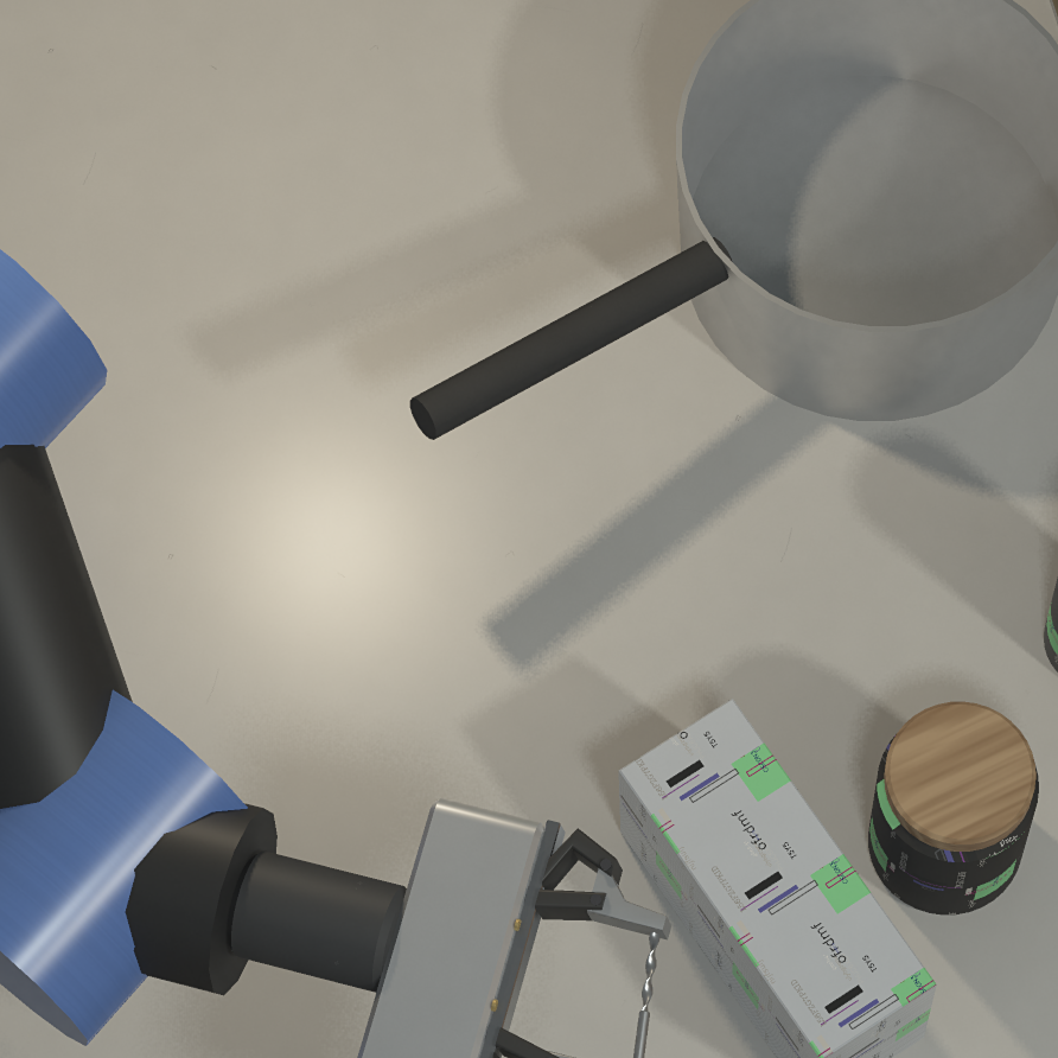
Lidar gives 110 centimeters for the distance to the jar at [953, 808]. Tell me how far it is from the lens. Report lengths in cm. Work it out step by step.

Depth = 110.0 cm (as stated)
Answer: 110.0 cm
